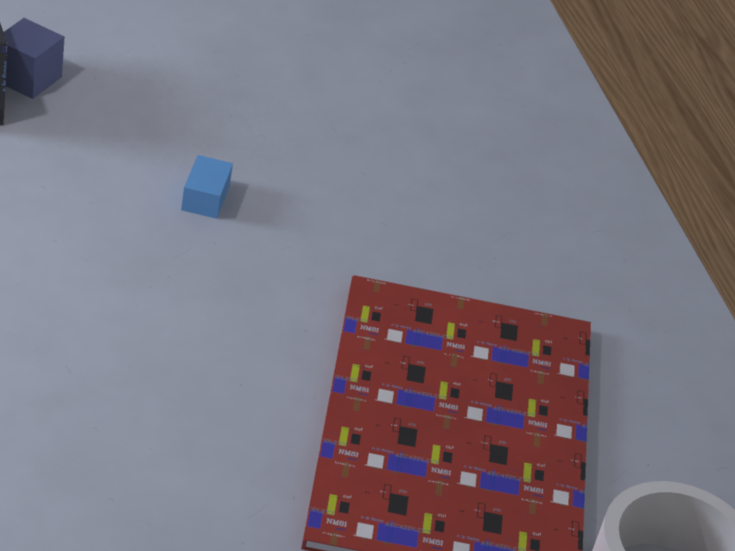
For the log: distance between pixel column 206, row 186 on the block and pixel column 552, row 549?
Around 0.373 metres.

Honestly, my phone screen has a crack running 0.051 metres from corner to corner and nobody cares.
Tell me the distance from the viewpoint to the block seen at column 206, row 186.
It's roughly 1.341 metres from the lens.

